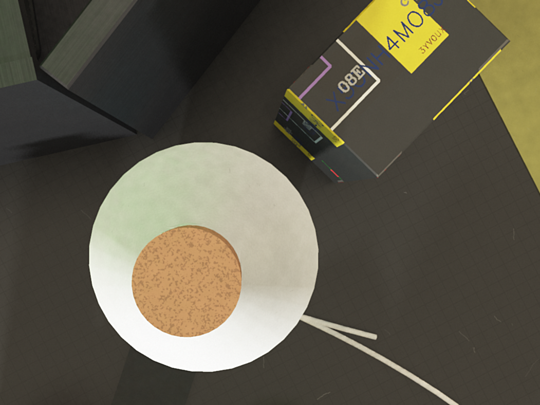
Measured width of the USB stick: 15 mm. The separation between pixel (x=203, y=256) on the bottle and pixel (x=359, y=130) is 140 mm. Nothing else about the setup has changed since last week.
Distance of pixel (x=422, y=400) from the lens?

approximately 431 mm

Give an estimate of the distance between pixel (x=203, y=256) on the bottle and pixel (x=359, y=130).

140 mm

